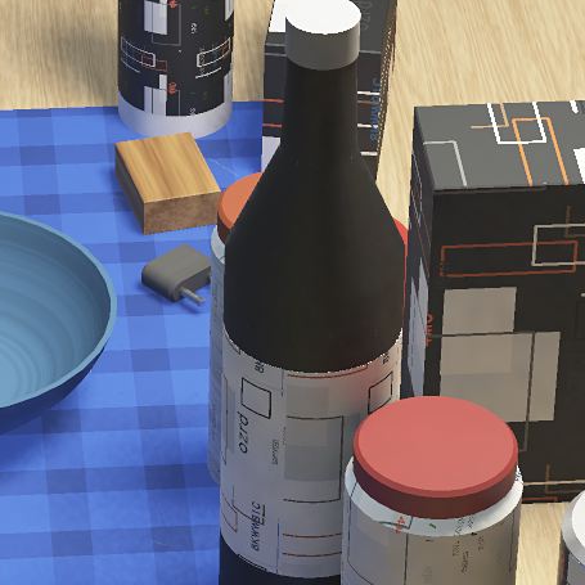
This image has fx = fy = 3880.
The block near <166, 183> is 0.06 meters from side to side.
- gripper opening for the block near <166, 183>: 0.06 meters
